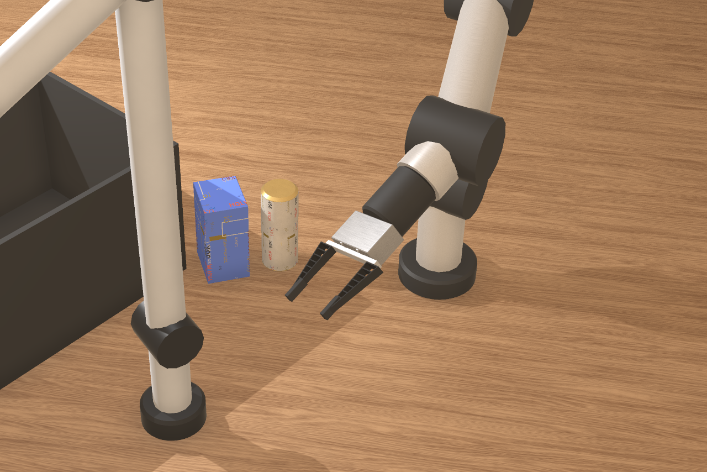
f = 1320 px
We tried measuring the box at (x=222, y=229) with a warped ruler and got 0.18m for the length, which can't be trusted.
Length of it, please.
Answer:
It measures roughly 0.15m.
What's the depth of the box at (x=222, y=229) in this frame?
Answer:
1.84m or so.
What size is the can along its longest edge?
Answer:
0.14m.
